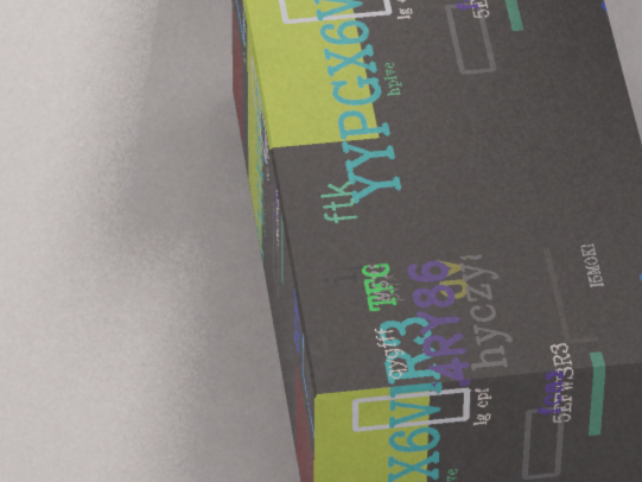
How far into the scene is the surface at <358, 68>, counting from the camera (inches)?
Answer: Estimated at 44.7 in.
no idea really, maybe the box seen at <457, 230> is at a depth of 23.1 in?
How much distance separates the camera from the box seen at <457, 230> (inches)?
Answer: Maybe 43.2 in.
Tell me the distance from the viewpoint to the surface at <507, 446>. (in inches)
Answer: It's about 42.6 in away.
